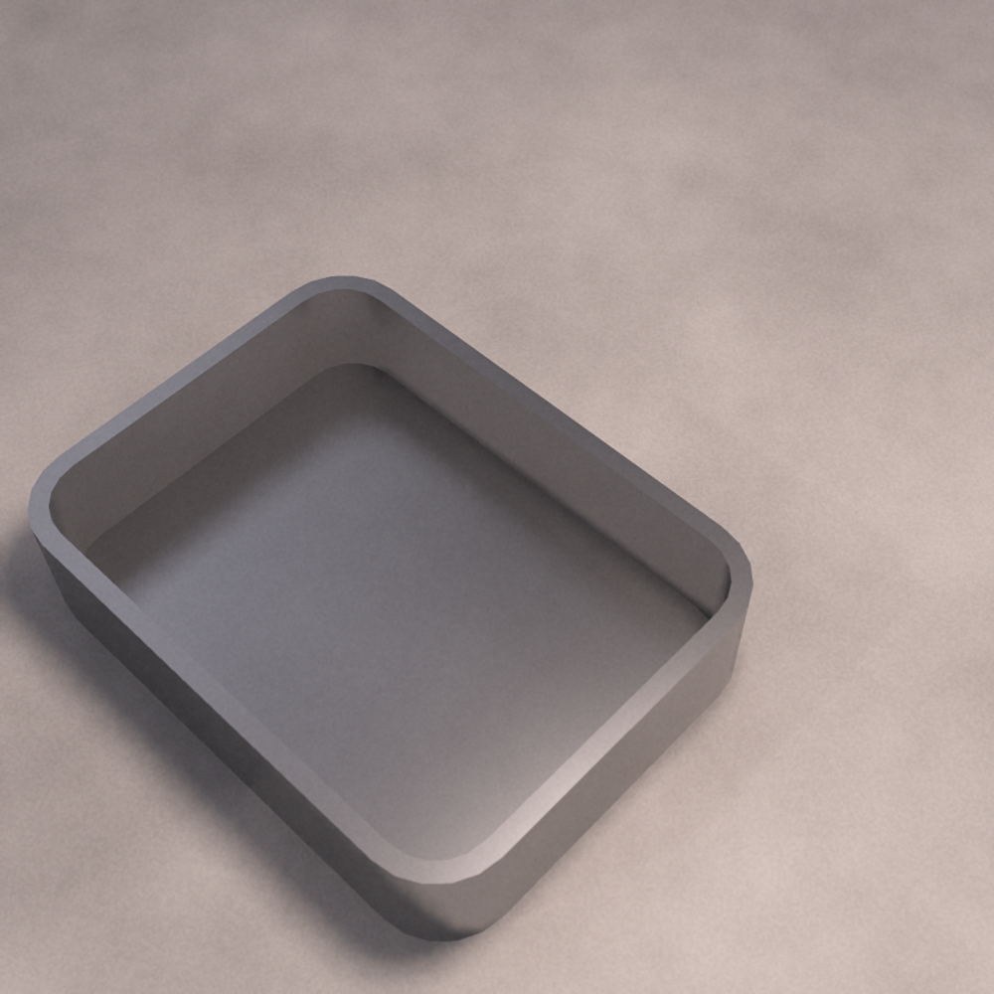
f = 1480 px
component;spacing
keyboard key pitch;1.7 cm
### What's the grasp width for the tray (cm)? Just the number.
12

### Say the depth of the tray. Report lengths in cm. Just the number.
30

